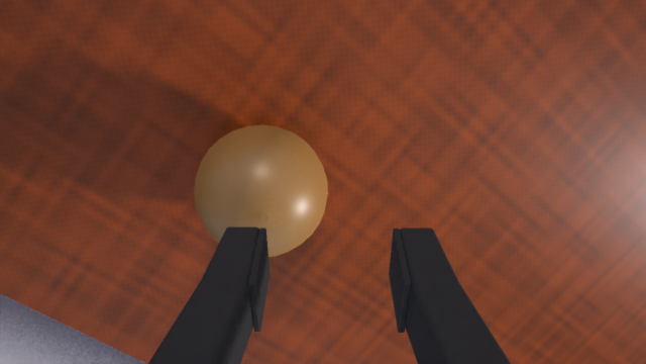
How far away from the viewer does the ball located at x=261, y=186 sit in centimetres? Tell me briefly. Around 13 cm.
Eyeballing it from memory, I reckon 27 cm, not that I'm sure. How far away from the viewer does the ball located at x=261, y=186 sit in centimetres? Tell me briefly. Looks like 13 cm.
